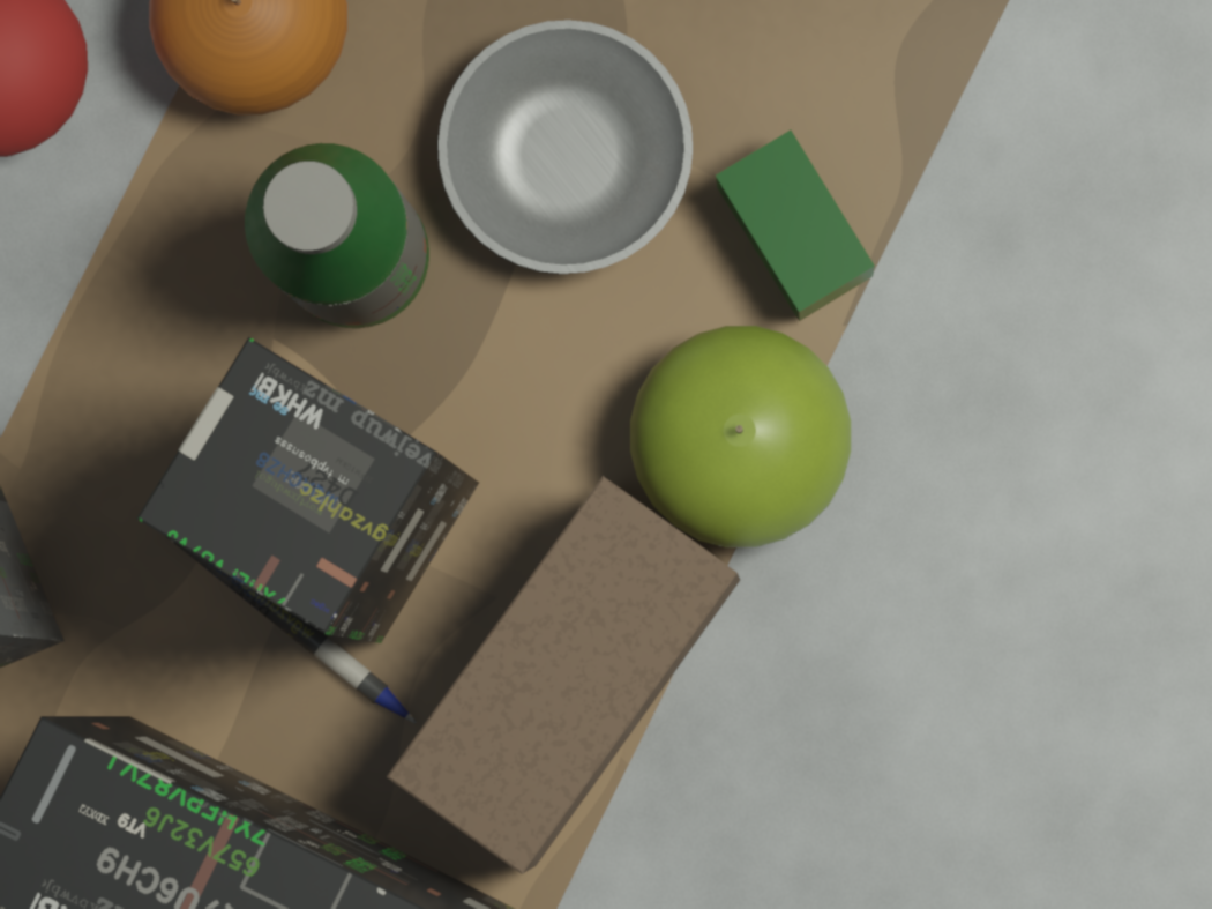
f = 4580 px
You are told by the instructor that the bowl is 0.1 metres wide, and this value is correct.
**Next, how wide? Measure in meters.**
0.1 metres

